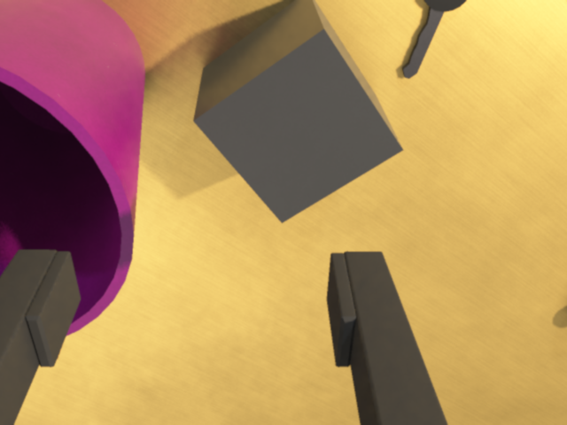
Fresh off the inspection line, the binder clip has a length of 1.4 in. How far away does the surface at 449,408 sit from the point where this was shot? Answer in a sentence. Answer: The depth of the surface at 449,408 is 14.2 in.
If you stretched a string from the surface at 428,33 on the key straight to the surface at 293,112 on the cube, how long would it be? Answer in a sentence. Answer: The vector from the surface at 428,33 on the key to the surface at 293,112 on the cube has a length of 3 in.
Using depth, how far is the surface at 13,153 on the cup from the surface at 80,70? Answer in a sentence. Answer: The straight-line distance between the surface at 13,153 on the cup and the surface at 80,70 is 3.6 in.
